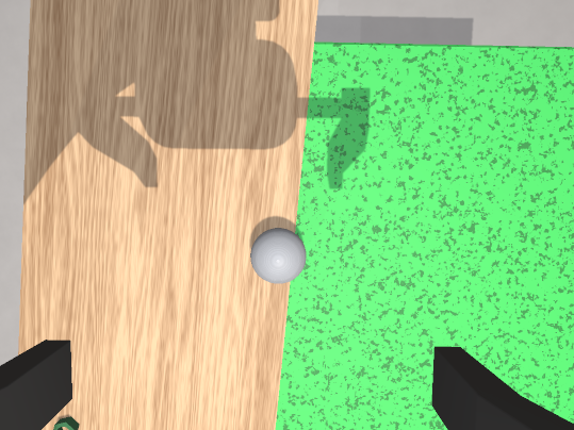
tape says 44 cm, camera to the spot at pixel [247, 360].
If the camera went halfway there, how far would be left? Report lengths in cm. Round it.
22
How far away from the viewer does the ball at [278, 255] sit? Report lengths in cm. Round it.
38
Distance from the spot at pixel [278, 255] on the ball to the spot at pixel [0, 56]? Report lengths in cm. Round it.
157
